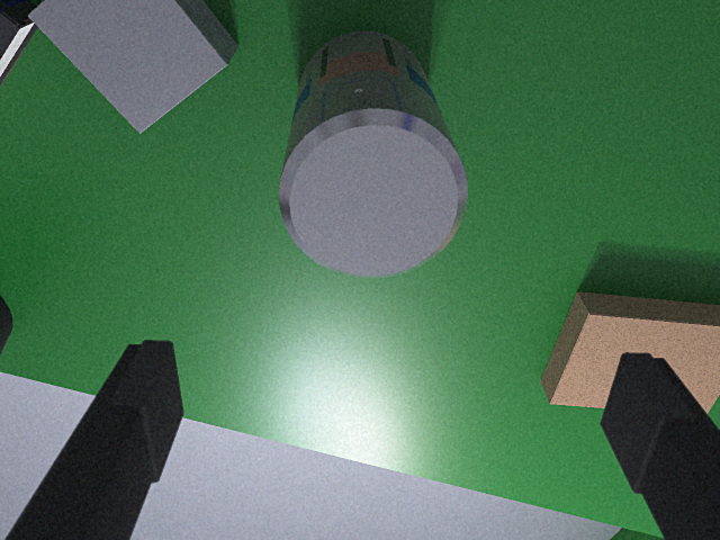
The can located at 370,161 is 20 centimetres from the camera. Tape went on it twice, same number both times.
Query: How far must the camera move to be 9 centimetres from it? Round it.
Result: 11 centimetres
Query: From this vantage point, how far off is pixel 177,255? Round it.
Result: 37 centimetres
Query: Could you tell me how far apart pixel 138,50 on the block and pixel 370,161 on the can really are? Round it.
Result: 13 centimetres
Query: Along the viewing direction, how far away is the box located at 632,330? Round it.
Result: 38 centimetres
